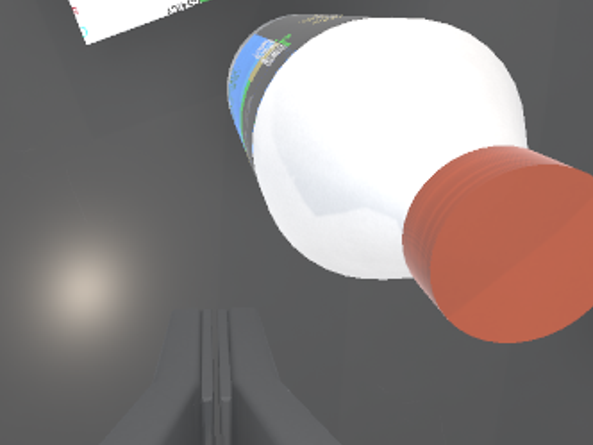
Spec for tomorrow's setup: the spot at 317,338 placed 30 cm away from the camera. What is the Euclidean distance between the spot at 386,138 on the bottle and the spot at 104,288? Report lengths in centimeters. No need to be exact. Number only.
24
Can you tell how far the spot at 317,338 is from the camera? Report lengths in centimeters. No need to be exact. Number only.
35
